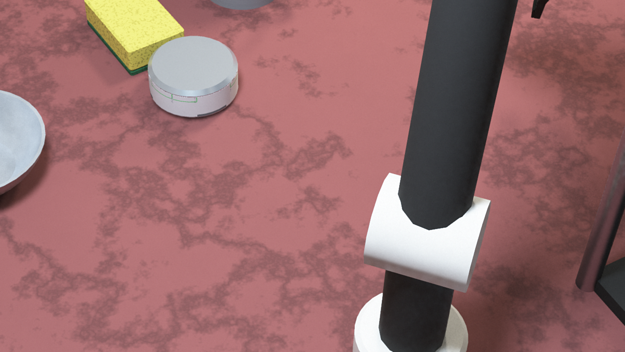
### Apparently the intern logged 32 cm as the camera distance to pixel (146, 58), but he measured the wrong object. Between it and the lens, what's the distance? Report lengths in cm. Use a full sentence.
The scene depth at pixel (146, 58) is 114.5 cm.

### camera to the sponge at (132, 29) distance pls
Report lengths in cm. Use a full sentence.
The sponge at (132, 29) is at a depth of 114.7 cm.

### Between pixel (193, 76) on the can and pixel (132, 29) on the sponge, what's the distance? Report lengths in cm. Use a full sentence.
In the real scene, pixel (193, 76) on the can and pixel (132, 29) on the sponge are separated by 9.2 cm, point to point.

